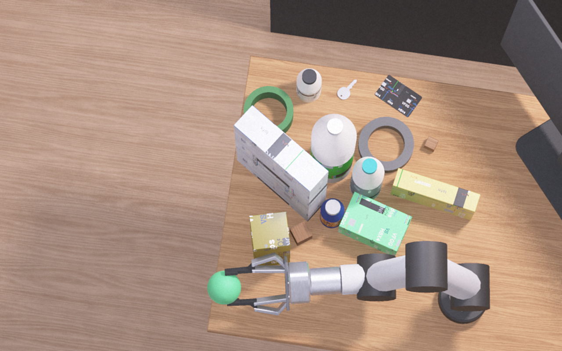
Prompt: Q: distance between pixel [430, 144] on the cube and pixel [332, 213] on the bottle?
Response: 0.27 metres

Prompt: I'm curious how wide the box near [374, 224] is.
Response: 0.09 metres

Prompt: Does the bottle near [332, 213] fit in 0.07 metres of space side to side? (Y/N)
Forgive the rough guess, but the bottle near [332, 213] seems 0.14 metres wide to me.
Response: Y

